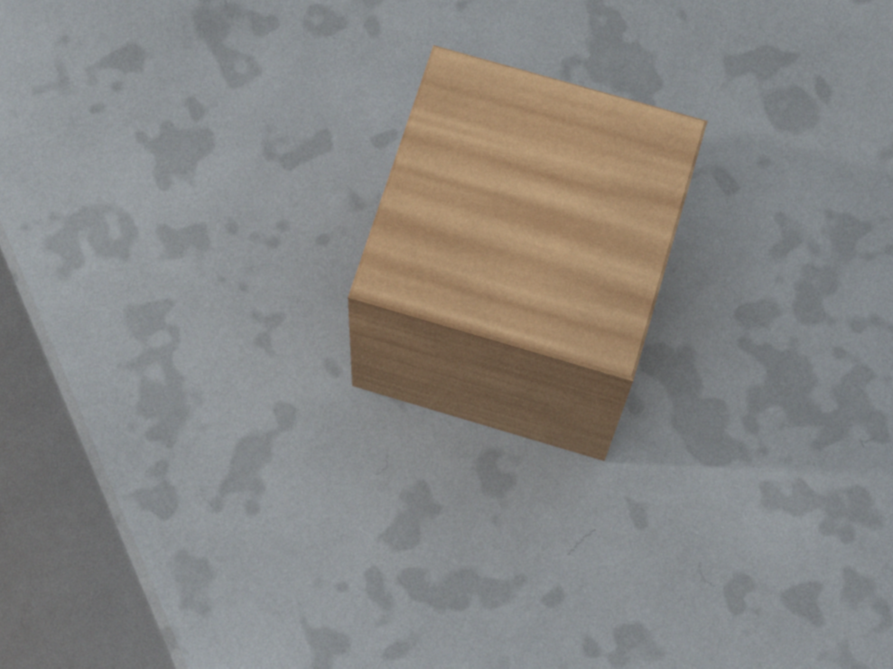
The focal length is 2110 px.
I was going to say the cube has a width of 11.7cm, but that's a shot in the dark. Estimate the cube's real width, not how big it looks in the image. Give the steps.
Distance from the camera ≈ 33.5 cm
Edges: (377, 211), (658, 291)
Apparent size = √((658 − 377)² + (291 − 211)²) = 292 px
Physical size = distance from the camera × apparent size / focal length = 33.5 × 292 / 2110 = 4.6 cm
